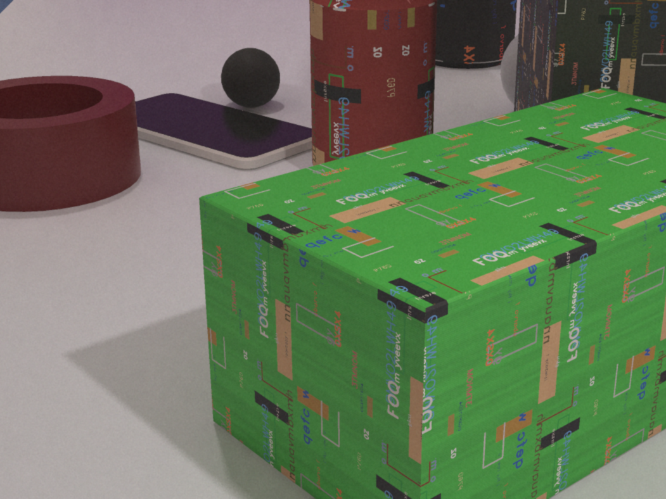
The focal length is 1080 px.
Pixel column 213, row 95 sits 817 mm from the camera.
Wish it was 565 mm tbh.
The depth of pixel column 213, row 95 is 817 mm.
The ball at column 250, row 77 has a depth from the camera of 760 mm.
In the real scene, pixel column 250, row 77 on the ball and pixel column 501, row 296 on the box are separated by 485 mm, point to point.
